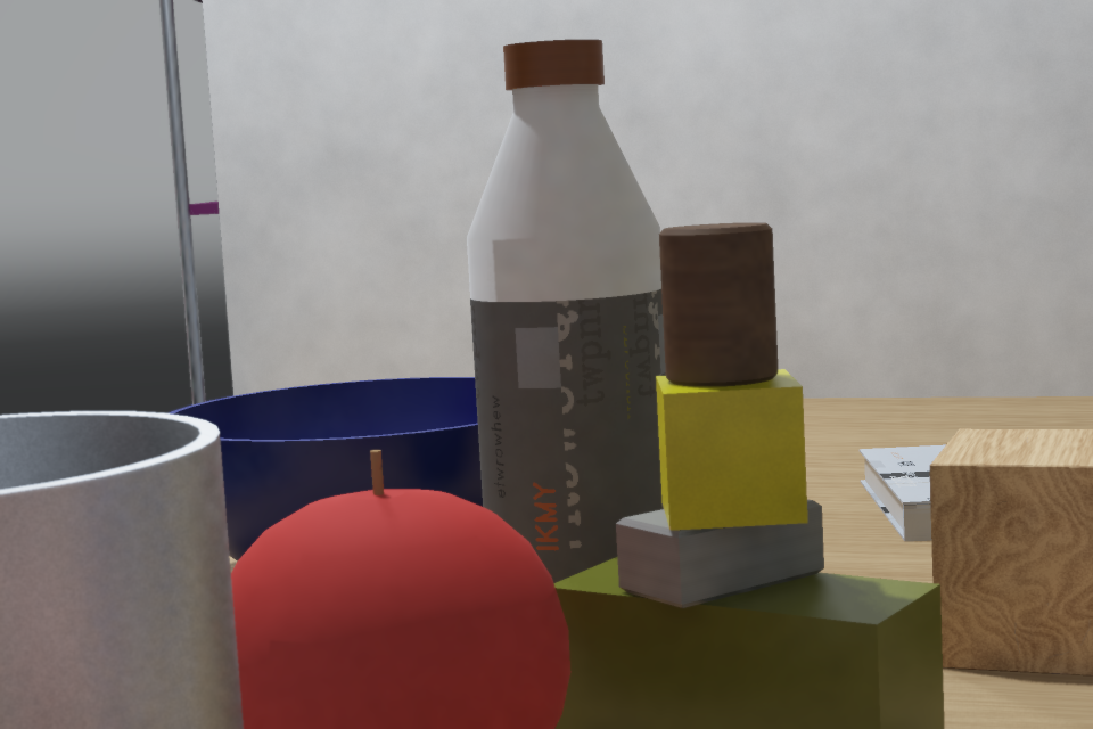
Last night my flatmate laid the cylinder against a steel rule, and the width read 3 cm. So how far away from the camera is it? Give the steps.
Actual span = 3.0 cm (your figure)
Endpoints: (663, 307), (774, 302)
Span in pixels = √((774 − 663)² + (307 − 302)²) = 111 px
Focal length ≈ 1700 px
Distance = focal length × actual span ÷ span in pixels = 1700 × 3.0 ÷ 111 = 45.9 cm
